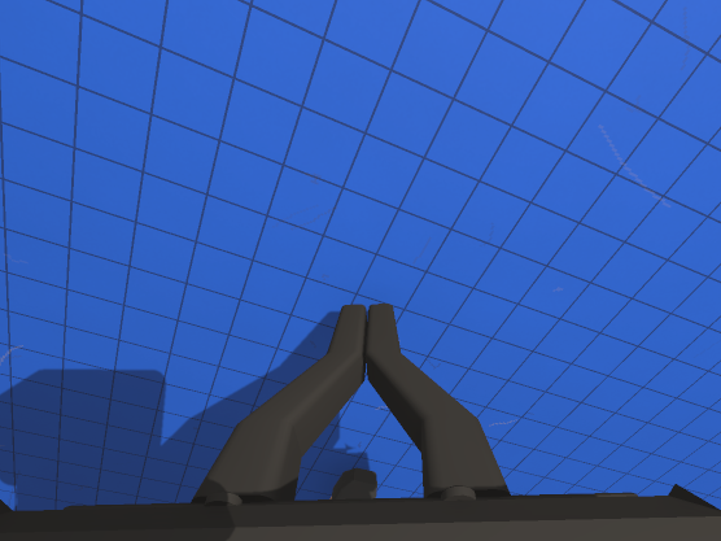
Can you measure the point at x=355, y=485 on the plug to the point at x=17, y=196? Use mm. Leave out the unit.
136
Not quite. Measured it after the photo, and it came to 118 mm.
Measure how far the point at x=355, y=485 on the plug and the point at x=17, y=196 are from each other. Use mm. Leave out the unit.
118
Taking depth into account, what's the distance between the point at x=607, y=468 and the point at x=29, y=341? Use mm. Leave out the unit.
175
